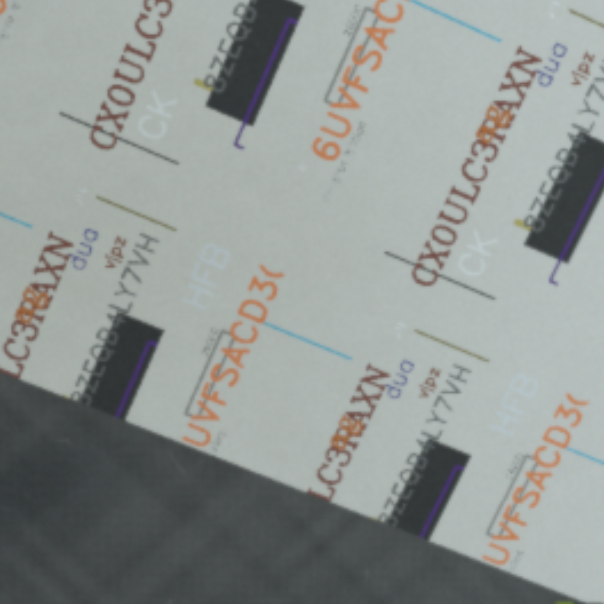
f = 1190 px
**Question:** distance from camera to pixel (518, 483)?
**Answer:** Roughly 23.5 cm

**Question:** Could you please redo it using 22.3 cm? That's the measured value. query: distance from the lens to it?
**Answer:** 22.3 cm

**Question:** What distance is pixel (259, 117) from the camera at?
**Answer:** Roughly 20.3 cm

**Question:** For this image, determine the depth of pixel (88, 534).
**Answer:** Roughly 21.9 cm

